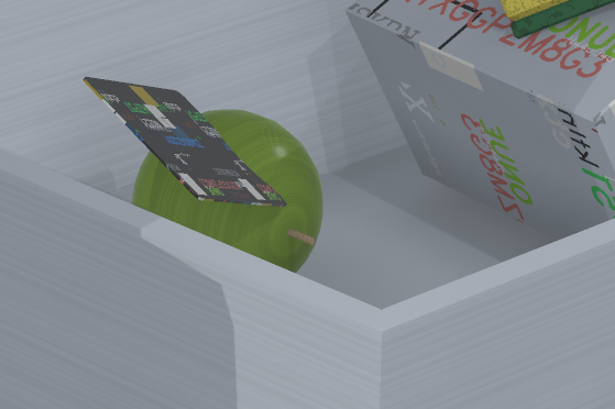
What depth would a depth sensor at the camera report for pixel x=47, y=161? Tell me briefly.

Estimated at 1344 mm.

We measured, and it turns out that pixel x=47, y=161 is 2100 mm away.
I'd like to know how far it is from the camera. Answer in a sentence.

That's 2100 mm.

